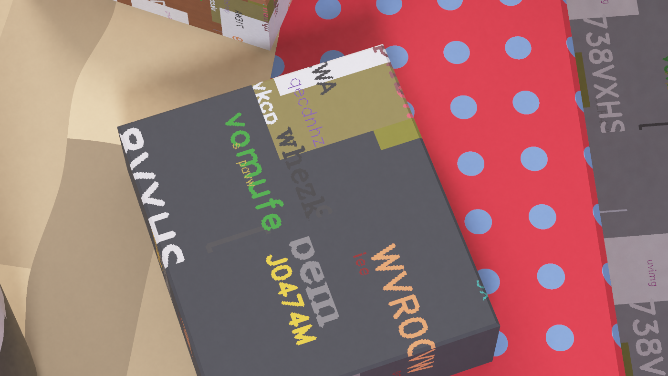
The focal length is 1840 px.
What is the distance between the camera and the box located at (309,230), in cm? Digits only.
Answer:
45.2
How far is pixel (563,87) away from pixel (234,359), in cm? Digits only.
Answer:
12.6
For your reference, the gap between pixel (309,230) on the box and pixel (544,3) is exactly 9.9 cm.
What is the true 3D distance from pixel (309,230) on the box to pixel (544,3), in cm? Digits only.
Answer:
9.9
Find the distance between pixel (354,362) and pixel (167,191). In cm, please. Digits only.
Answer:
6
